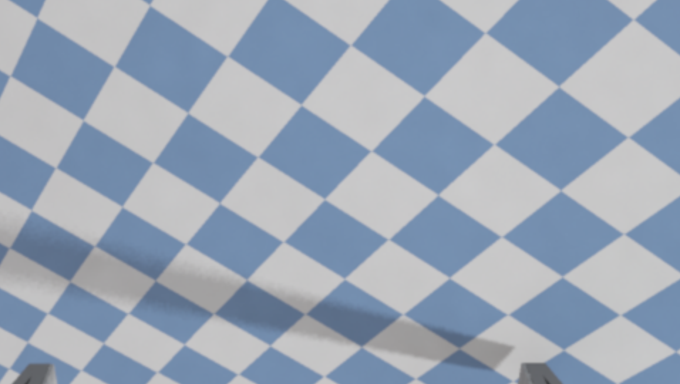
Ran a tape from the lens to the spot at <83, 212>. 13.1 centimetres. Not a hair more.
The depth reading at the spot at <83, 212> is 13.1 centimetres.
